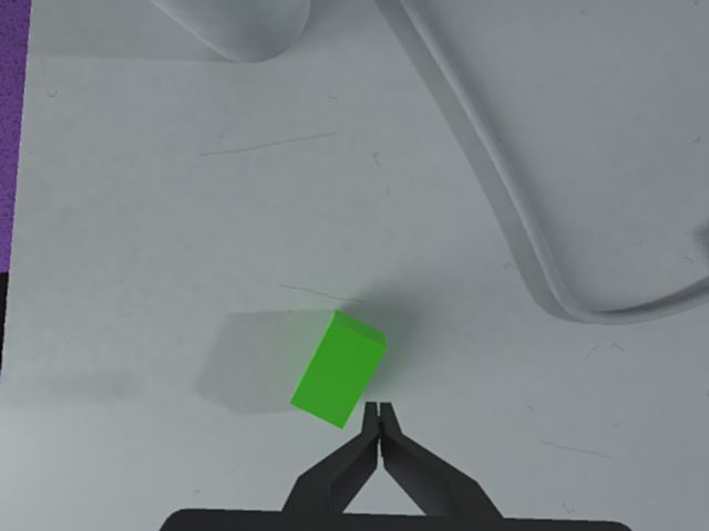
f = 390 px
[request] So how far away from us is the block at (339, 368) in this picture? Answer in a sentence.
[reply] The depth is 7.2 in.
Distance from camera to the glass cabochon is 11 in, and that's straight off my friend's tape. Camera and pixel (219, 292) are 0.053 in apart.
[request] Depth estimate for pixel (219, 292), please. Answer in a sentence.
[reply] About 8 in, going by the photo. Is 0.053 in a typo?
